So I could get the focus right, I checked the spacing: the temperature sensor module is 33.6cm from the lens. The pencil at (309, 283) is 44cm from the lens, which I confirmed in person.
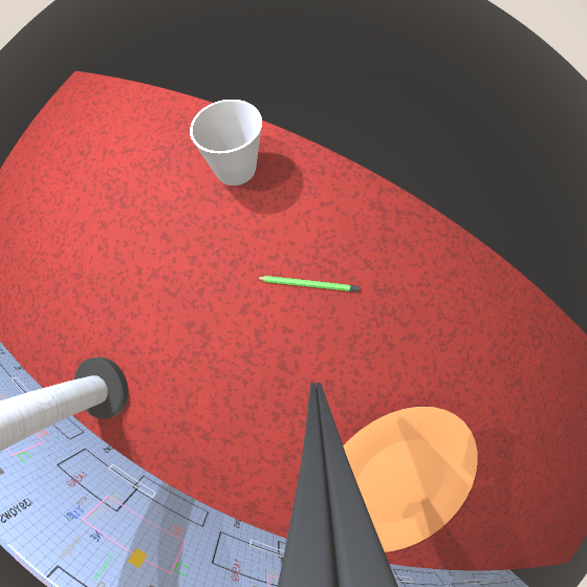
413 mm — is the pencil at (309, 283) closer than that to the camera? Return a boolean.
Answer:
False
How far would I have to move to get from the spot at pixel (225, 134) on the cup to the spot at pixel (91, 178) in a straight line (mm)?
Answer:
I get 287 mm.
